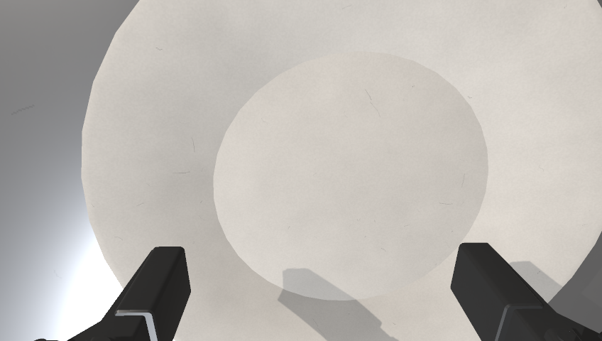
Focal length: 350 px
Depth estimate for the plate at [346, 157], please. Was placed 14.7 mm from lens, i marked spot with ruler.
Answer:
About 14.7 centimetres, going by the photo. Is 14.7 mm a typo?
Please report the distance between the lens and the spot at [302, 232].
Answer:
Around 16.1 centimetres.
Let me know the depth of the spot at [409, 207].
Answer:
Its depth is about 15.8 centimetres.
